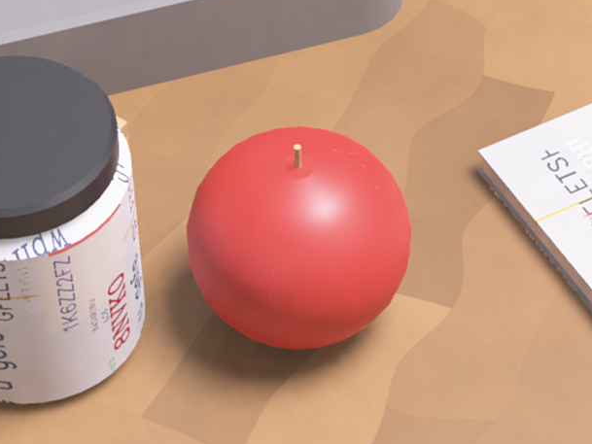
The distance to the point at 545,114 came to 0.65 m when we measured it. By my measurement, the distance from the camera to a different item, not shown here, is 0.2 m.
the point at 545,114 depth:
0.65 m
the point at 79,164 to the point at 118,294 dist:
0.05 m
